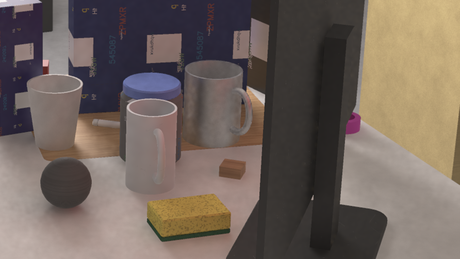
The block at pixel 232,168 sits 6 feet from the camera.
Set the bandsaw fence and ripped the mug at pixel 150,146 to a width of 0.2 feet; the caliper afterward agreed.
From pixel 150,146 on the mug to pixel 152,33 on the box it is 1 foot.
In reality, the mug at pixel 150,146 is 0.2 feet wide.
